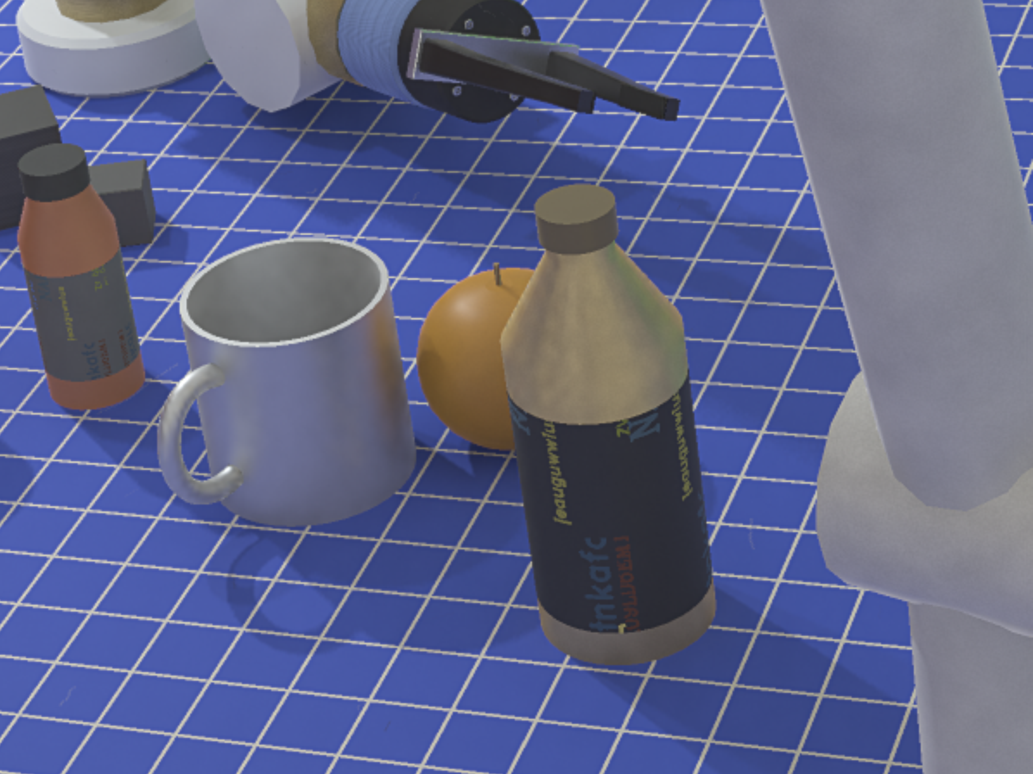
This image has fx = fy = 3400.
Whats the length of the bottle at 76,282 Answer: approx. 0.12m
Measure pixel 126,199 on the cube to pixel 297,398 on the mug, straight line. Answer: approx. 0.28m
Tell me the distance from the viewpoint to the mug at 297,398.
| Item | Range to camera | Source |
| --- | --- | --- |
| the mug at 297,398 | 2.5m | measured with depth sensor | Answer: 2.5m
